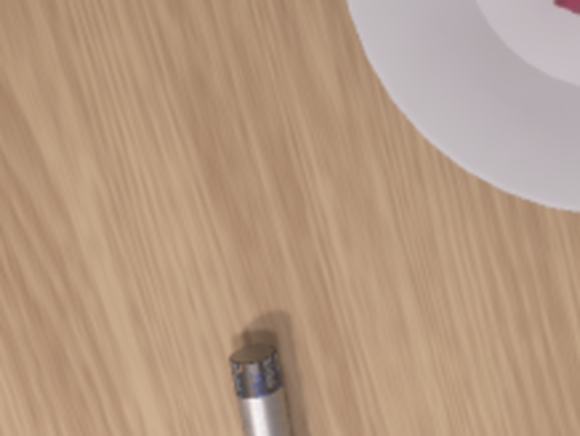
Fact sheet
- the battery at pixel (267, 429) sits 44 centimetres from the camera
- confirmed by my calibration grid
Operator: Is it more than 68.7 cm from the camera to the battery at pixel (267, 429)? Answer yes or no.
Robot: no
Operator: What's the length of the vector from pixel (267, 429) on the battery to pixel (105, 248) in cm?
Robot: 11
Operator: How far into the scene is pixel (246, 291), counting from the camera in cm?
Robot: 44.6
